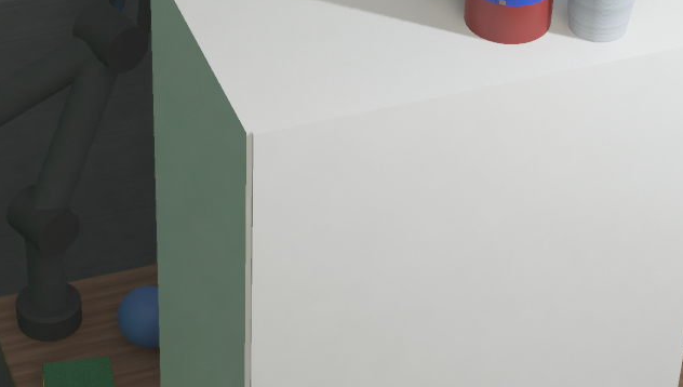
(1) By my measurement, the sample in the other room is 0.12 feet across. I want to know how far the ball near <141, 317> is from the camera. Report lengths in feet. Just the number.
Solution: 8.2
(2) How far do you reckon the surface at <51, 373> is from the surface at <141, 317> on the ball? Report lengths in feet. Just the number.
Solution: 0.4
